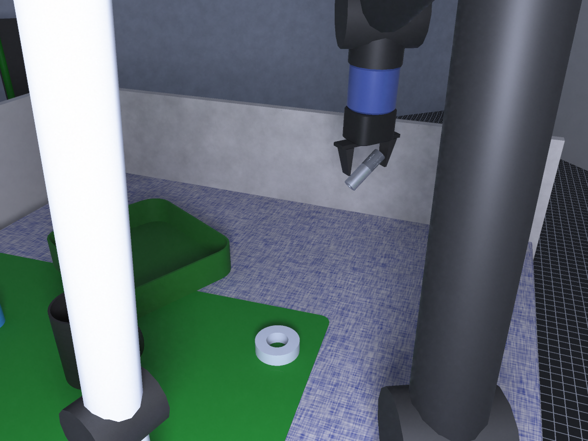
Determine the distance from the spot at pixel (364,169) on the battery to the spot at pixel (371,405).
0.34 m
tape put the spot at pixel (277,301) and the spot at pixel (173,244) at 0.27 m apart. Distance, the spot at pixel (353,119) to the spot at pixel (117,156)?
It comes to 0.473 m.
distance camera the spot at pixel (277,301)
Depth: 0.864 m.
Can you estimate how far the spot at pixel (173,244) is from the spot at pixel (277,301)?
I get 0.27 m.
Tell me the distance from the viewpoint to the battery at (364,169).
0.789 m.
